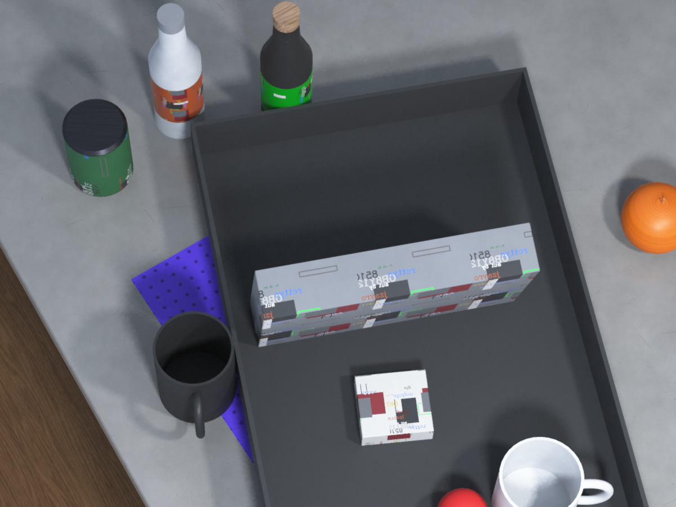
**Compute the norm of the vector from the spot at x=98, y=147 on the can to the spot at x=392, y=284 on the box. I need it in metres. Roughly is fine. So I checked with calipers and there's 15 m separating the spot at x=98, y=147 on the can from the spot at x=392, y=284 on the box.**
15 m can't be right. It looks like about 0.4 m.

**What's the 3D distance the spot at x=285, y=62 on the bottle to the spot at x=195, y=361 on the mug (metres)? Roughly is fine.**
0.4 m

